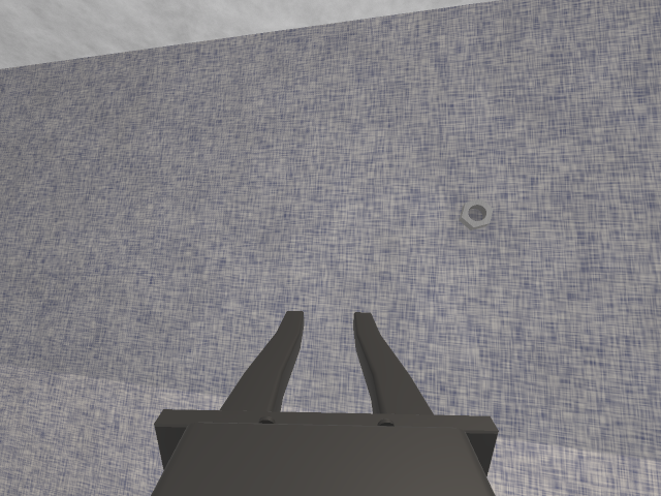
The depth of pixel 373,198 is 33 cm.
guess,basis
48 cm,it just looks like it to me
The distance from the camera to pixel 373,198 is 33 cm.
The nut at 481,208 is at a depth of 30 cm.
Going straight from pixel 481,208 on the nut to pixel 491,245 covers 4 cm.
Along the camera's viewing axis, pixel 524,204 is 30 cm out.
